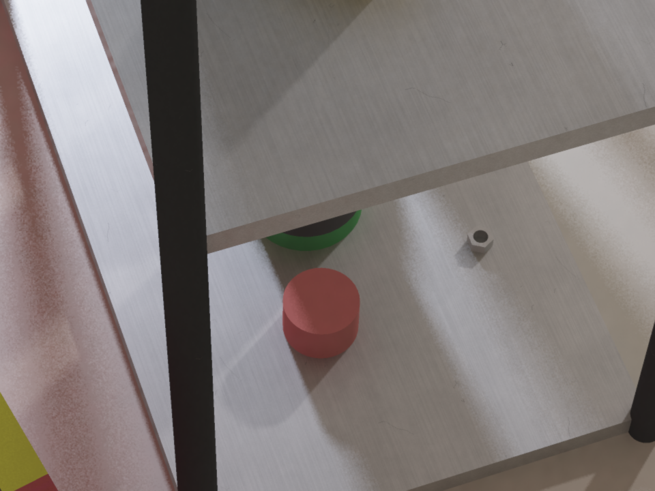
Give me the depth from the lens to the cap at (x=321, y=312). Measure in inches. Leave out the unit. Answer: 50.8
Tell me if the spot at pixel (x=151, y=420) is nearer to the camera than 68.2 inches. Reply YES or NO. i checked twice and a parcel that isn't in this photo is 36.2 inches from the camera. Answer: YES
